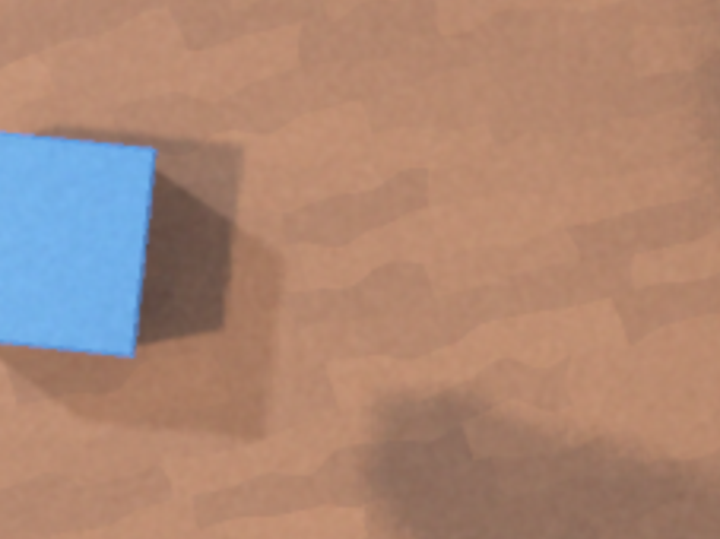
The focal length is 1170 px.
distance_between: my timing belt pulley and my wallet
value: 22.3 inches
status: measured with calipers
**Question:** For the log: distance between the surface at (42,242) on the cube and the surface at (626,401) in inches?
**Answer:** Approx. 5.2 inches.

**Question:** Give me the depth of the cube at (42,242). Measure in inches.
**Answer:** Approx. 8.1 inches.

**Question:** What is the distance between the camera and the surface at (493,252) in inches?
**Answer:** Approx. 10.3 inches.

